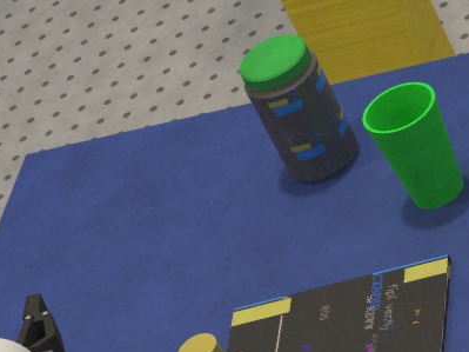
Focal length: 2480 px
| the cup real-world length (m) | 0.12 |
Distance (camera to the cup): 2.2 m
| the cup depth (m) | 2.2 |
